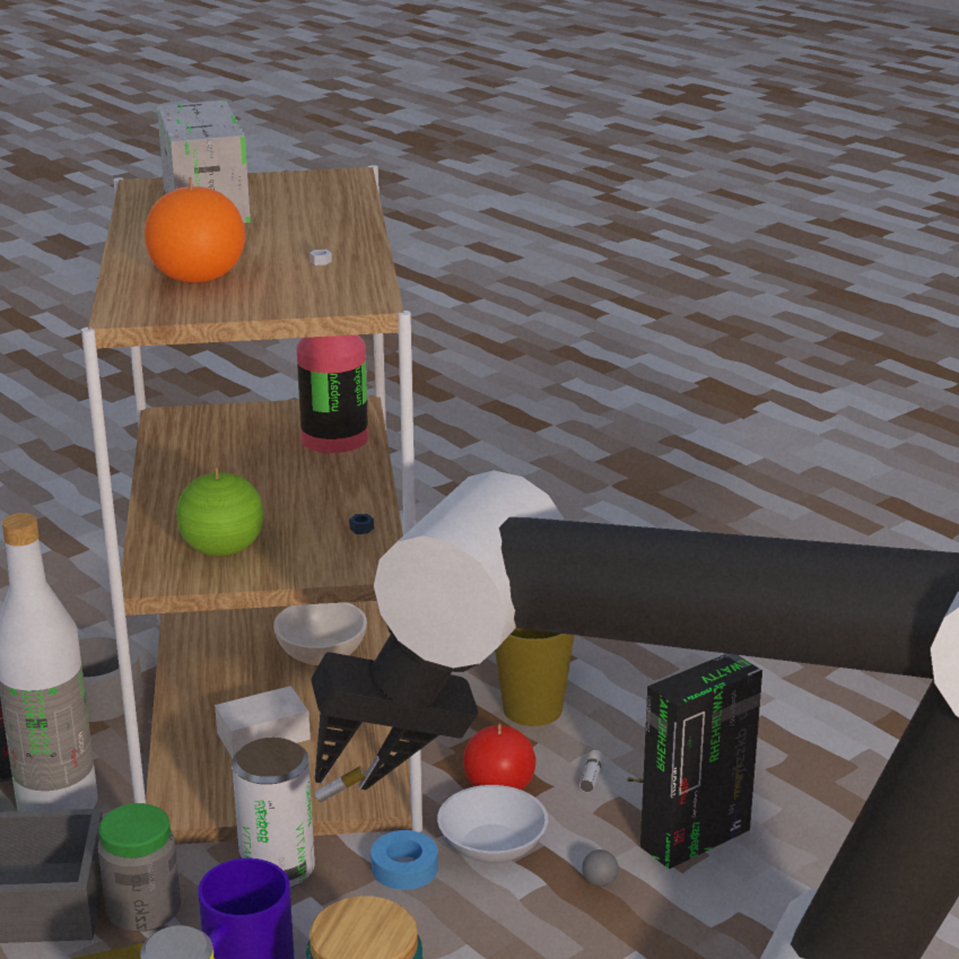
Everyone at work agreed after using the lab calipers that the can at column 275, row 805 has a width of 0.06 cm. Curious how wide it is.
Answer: That 0.06 cm doesn't fit this picture. I'd estimate 0.06 meters.
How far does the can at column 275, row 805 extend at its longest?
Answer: 0.11 meters.
